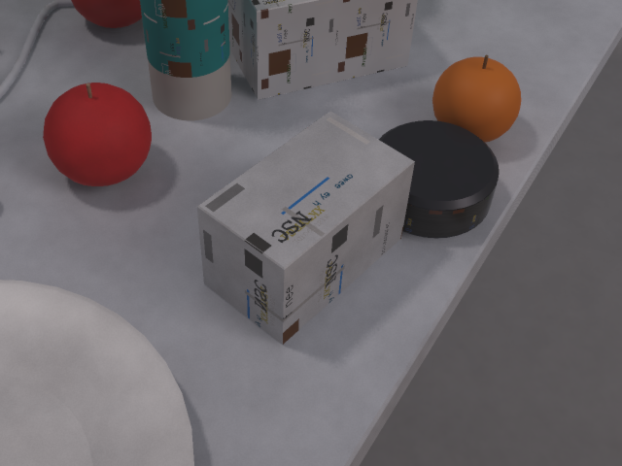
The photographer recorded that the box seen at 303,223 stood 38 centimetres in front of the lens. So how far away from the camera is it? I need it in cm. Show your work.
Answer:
Depth = 38.0 cm (given)
So the depth is 38.0 cm.
